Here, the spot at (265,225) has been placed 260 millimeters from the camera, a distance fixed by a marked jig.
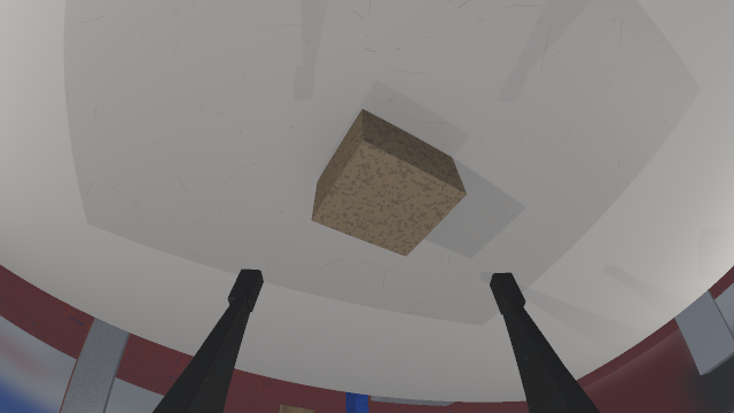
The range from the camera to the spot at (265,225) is 260 millimeters.
